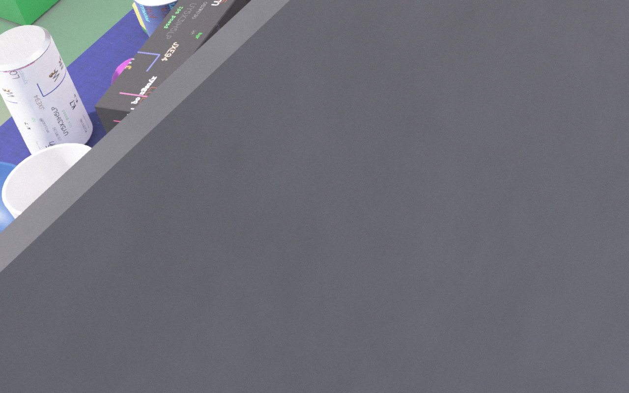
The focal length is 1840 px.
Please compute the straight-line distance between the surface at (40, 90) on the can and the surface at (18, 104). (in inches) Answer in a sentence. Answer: A string stretched from the surface at (40, 90) on the can to the surface at (18, 104) would measure 1.1 inches.
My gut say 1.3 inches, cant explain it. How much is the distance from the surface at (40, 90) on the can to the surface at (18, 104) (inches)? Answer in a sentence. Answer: A string stretched from the surface at (40, 90) on the can to the surface at (18, 104) would measure 1.1 inches.
